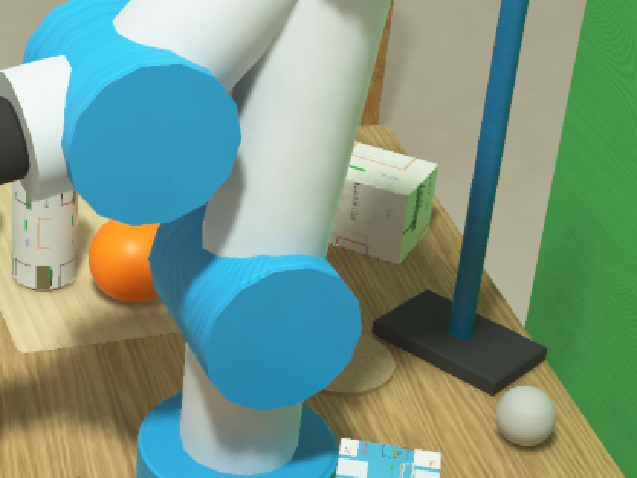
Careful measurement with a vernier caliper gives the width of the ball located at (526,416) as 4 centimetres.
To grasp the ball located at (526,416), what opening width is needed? 4 centimetres.
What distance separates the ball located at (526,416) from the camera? 112 centimetres.
